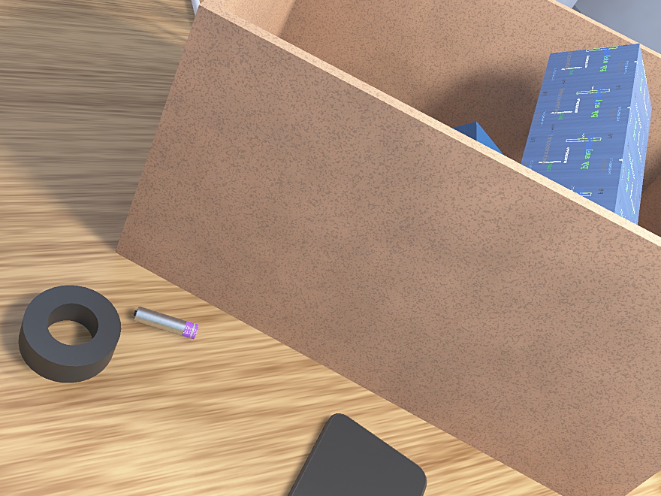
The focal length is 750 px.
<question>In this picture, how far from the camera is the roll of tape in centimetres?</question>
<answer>45.9cm</answer>
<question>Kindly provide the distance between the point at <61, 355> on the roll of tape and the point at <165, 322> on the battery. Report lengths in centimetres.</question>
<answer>8cm</answer>
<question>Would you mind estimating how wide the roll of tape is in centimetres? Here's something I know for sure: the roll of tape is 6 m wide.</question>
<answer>I think there's been a mix-up: it looks like 6cm, not 6 m.</answer>
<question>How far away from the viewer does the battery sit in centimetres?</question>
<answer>51.6cm</answer>
